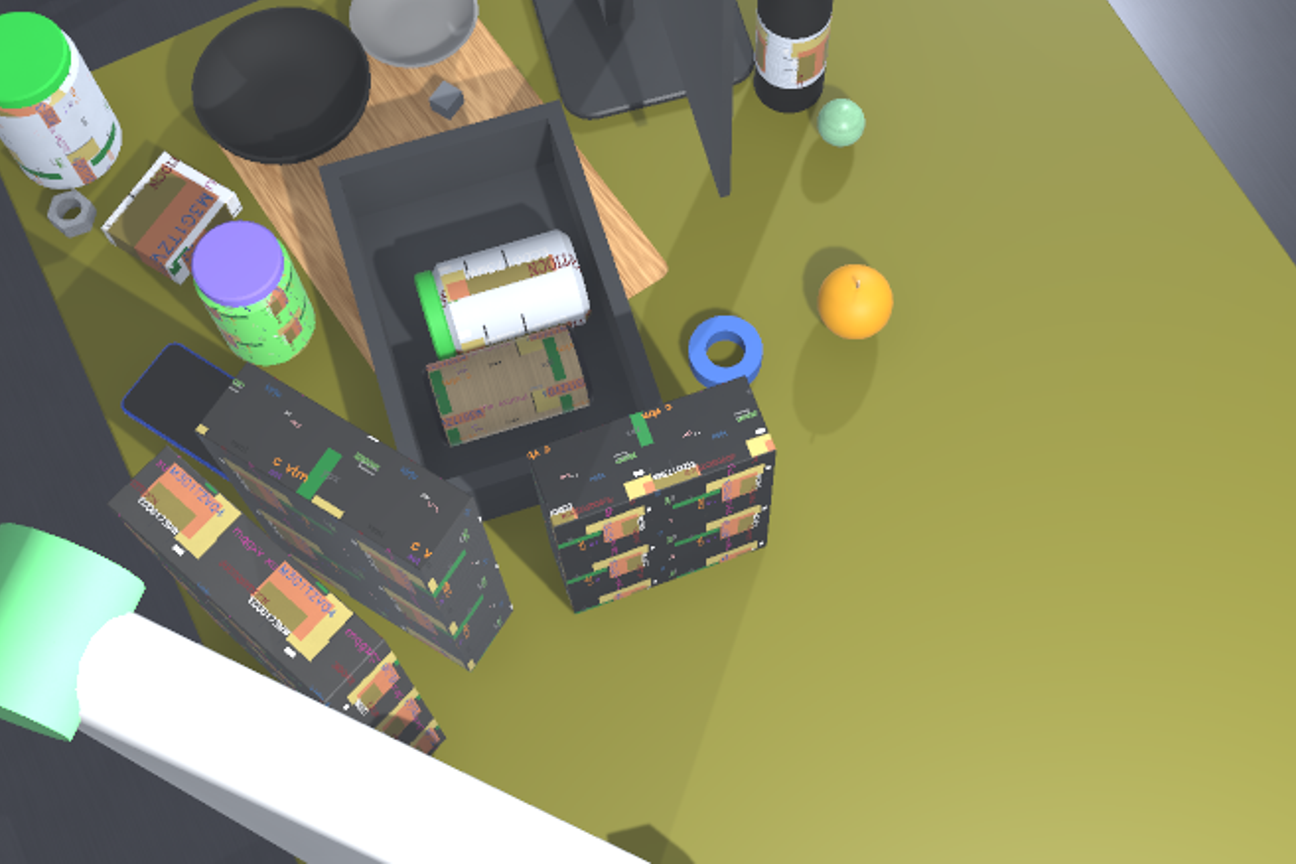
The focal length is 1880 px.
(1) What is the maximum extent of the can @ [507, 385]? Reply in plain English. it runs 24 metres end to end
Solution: I think there's been a mix-up: it looks like 0.12 metres, not 24 metres.
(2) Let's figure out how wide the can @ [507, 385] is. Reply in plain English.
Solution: Around 0.06 metres across.
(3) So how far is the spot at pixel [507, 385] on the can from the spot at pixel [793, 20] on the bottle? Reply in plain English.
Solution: I get 0.36 metres.
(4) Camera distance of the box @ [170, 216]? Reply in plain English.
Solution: 1.53 metres or so.
